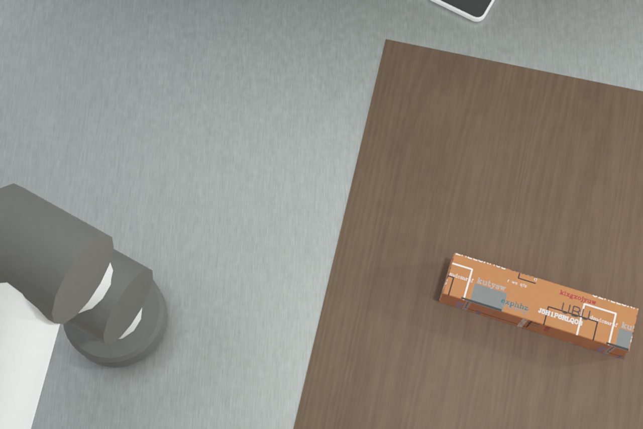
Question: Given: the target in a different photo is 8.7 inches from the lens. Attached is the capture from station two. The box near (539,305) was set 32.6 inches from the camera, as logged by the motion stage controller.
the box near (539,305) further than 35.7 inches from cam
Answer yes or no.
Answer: no

